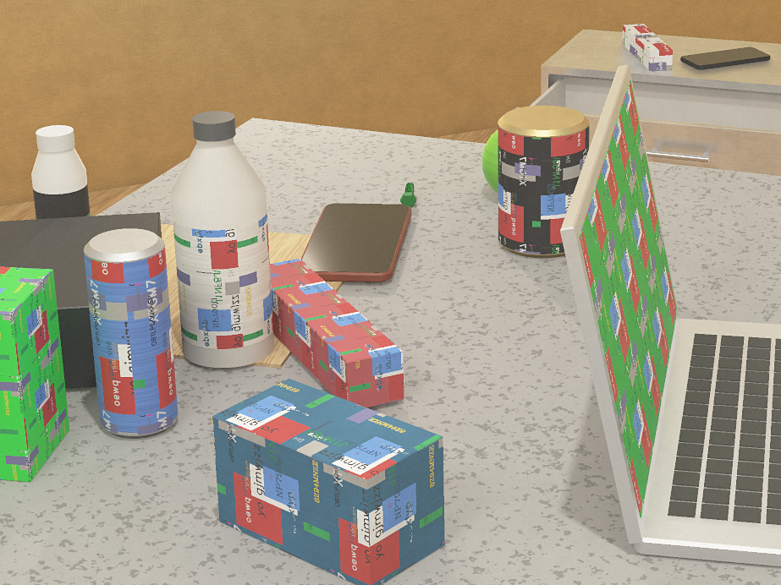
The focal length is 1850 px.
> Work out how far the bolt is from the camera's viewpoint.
~1.63m
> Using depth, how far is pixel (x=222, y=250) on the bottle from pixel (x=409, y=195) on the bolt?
~0.36m
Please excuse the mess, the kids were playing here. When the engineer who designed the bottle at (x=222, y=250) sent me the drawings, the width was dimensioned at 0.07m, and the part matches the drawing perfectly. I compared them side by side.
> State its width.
0.07m
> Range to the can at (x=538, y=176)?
~1.56m
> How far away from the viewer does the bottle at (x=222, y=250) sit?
~1.36m
